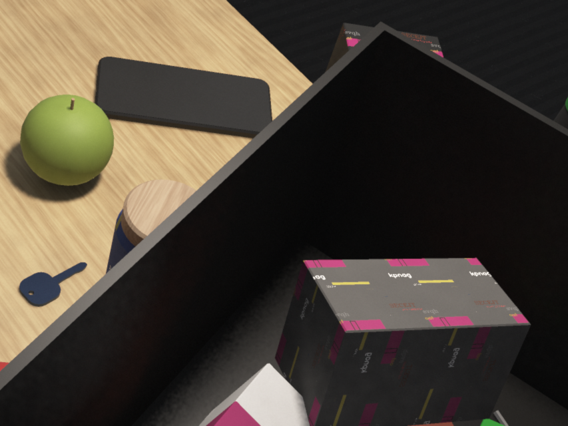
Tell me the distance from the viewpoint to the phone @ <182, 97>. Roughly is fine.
approx. 92 cm
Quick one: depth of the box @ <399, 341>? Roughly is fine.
approx. 57 cm
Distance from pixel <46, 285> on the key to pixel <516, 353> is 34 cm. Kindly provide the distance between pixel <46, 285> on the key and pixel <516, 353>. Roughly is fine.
34 cm
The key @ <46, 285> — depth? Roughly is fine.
approx. 75 cm
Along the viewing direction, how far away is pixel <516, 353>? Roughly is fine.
approx. 60 cm
